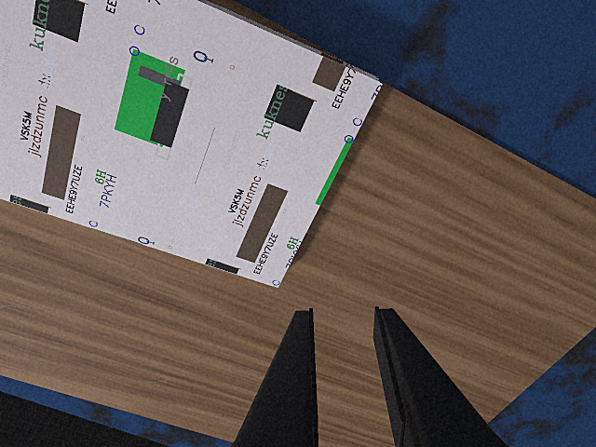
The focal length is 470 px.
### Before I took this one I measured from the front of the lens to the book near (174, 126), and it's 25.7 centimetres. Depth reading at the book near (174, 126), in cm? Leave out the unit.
25.7

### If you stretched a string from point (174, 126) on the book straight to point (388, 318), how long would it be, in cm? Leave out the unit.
16.7

